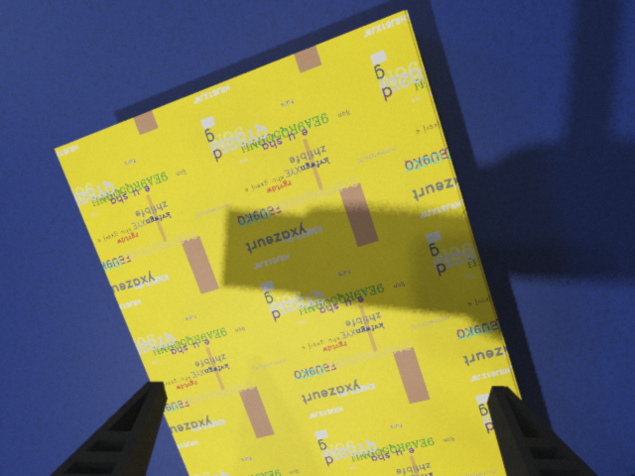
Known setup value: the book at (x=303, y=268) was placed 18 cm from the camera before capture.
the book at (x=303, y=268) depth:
18 cm.
